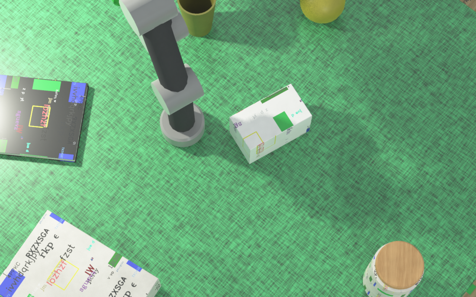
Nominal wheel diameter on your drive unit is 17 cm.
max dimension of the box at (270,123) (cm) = 13
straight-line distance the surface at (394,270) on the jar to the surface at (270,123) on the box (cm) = 33
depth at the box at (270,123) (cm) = 158
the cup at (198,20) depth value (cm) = 164
